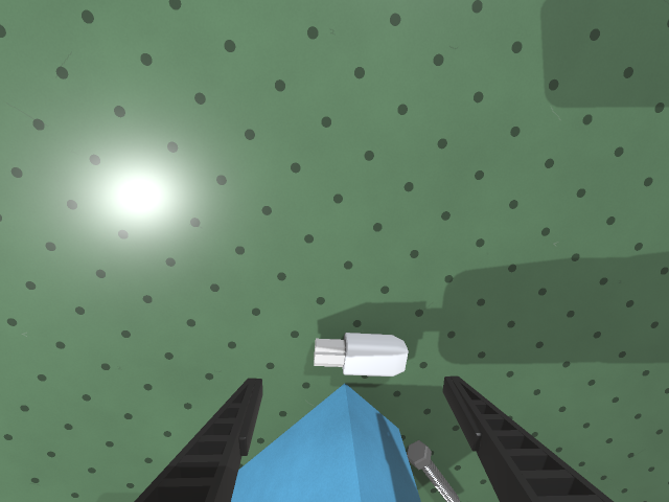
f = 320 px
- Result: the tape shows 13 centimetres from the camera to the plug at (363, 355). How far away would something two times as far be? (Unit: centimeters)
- 26 centimetres
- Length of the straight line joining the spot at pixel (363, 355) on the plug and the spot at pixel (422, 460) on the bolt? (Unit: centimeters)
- 7 centimetres
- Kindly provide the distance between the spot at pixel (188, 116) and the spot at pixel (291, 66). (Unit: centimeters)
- 4 centimetres
